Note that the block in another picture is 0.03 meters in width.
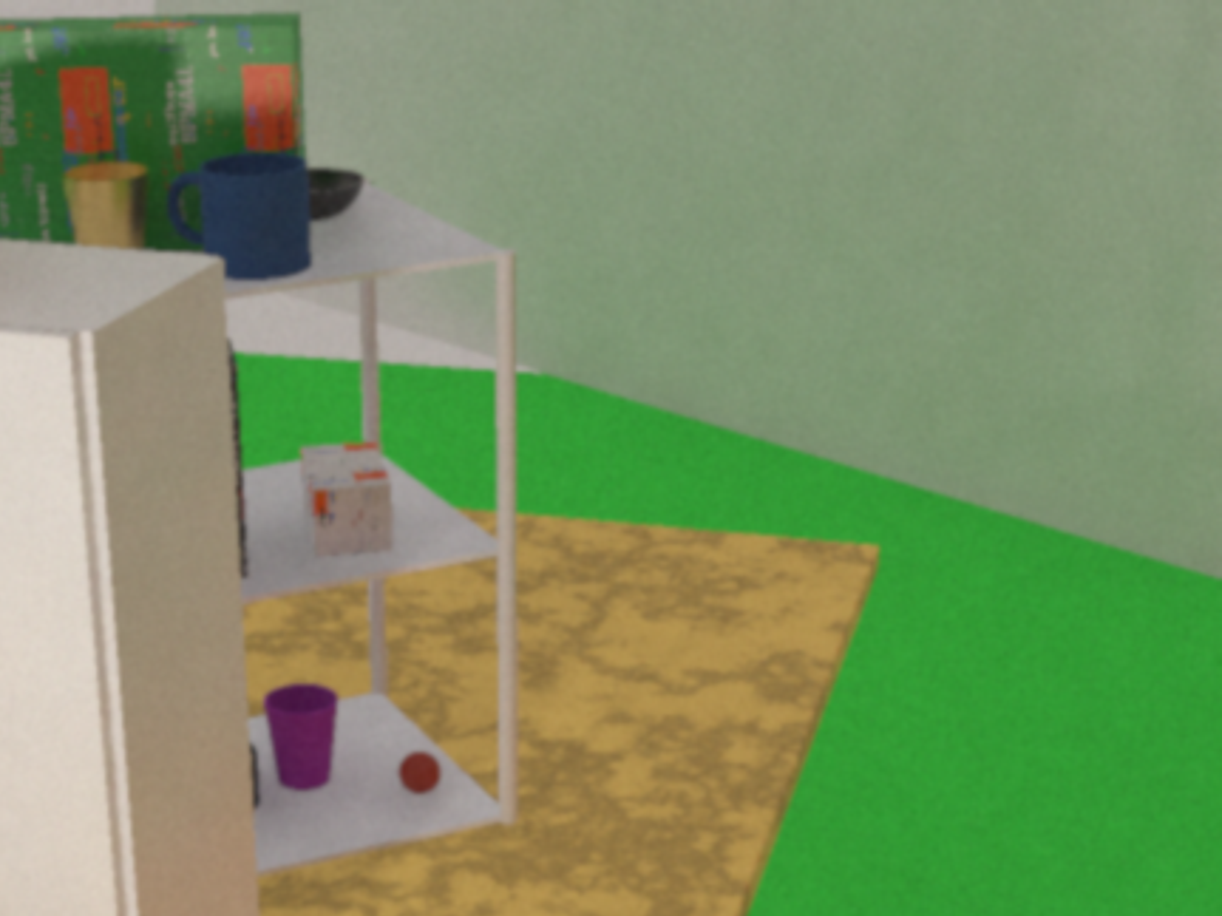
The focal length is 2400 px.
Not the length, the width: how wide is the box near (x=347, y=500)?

0.07 meters

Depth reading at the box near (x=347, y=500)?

2.05 meters

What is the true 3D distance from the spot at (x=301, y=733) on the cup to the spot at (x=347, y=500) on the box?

0.26 meters

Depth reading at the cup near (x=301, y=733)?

2.21 meters

